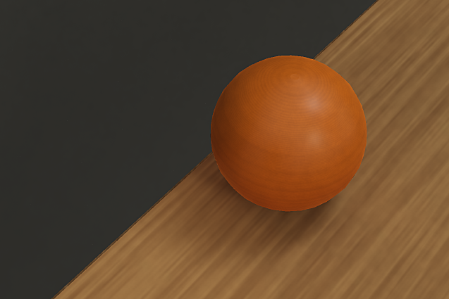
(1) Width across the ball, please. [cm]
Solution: 6 cm
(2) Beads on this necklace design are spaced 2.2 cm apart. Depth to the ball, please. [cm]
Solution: 35 cm
